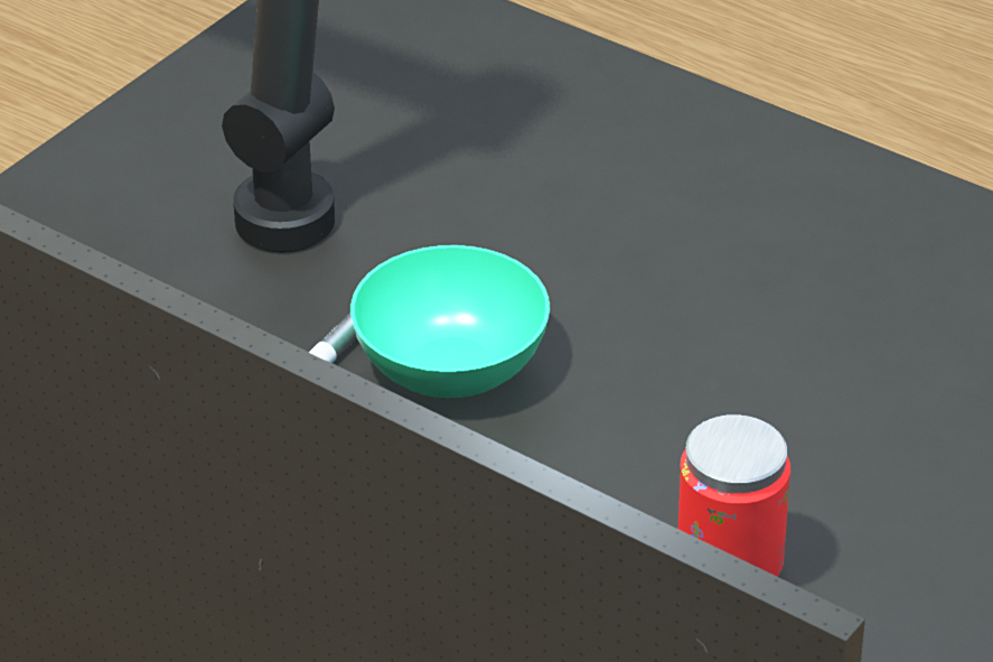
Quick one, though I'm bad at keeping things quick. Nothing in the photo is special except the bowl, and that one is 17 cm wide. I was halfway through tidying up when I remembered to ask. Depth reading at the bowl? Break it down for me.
Real size ≈ 17.0 cm (your figure)
Edges: (353, 321), (546, 321)
Size in pixels = 546 - 353 = 193 px
Focal length ≈ 2970 px
Distance from the camera = focal length × real size / size in pixels = 2970 × 17.0 / 193 = 261.6 cm
